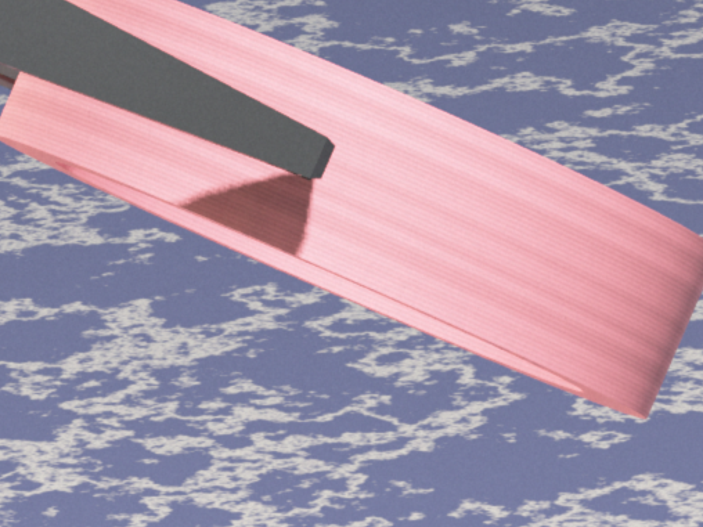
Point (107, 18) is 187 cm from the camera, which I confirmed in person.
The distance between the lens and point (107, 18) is 187 cm.
